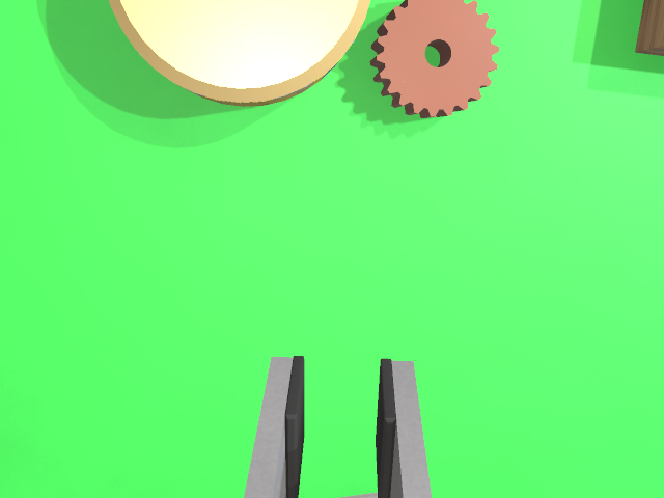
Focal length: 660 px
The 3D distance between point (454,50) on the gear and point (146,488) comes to 206 millimeters.
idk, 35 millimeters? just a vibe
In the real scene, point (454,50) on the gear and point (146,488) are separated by 206 millimeters, point to point.
